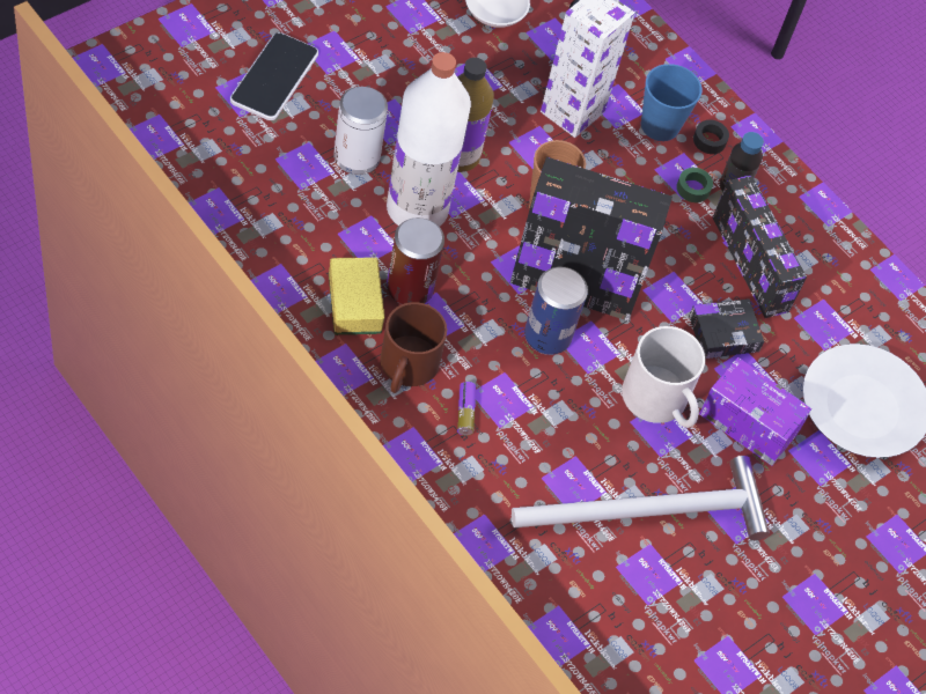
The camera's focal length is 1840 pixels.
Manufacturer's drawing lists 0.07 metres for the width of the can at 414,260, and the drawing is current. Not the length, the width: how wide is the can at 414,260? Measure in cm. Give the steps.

Actual size = 7.0 cm (as stated)
So the width is 7.0 cm.
